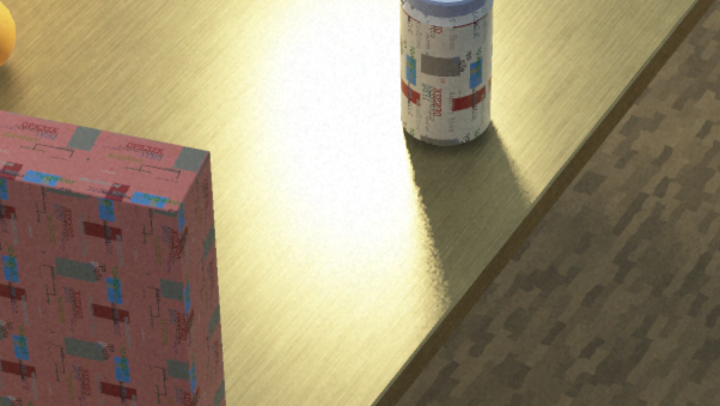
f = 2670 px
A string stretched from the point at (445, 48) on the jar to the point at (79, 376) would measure 1.5 feet.
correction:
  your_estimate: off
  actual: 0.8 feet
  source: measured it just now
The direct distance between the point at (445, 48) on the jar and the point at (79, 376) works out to 0.8 feet.
